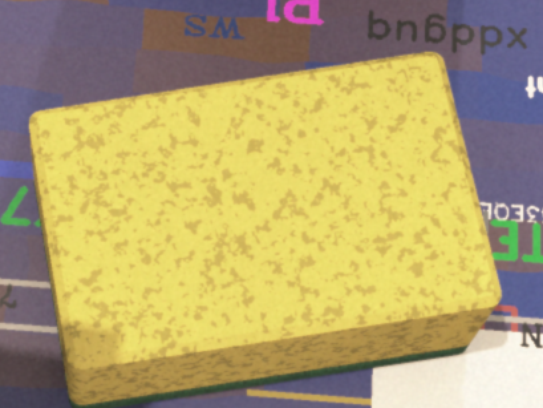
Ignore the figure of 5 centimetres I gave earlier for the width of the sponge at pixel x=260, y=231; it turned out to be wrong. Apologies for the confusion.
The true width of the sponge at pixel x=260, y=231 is 10 centimetres.
